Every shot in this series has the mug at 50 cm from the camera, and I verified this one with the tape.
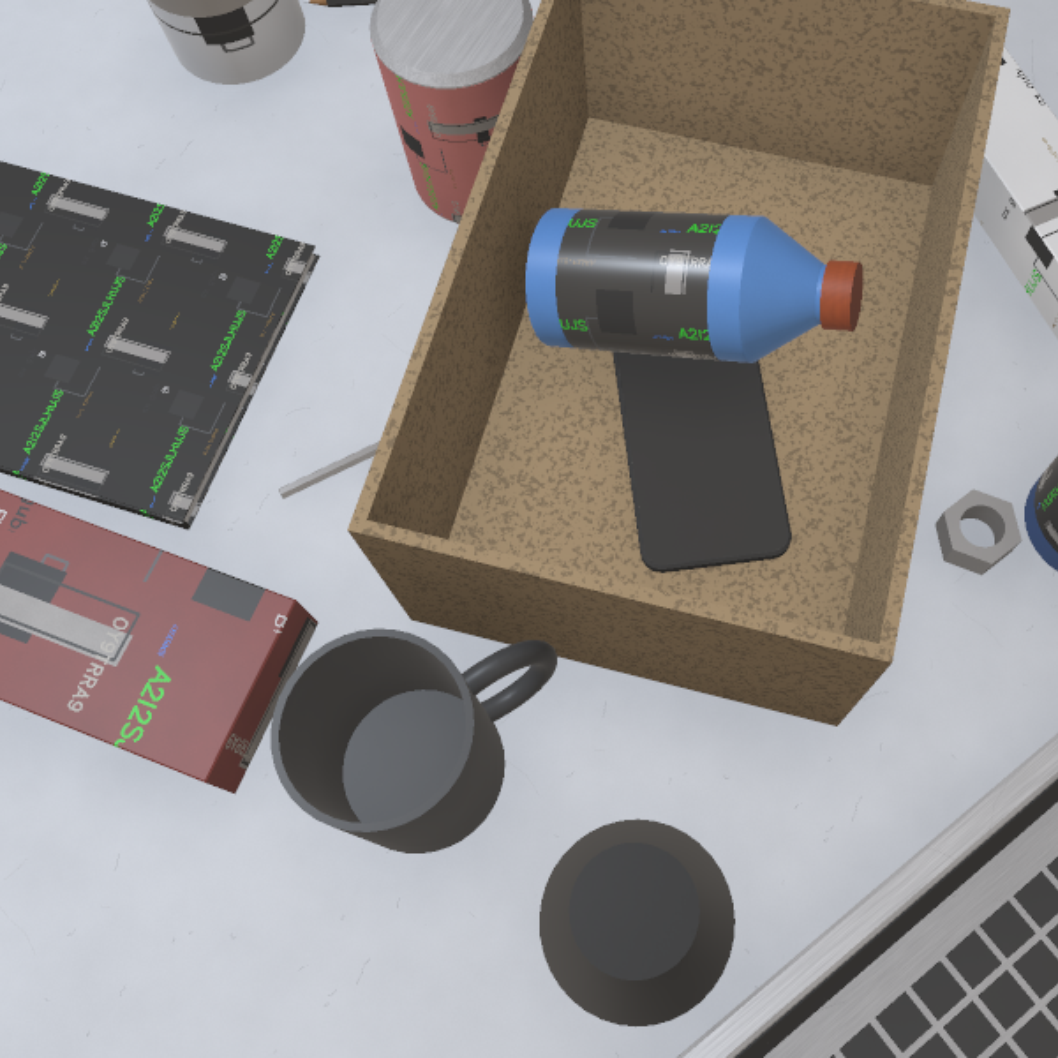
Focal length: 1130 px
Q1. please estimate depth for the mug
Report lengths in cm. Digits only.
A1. 50

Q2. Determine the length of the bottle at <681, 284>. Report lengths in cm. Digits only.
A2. 15

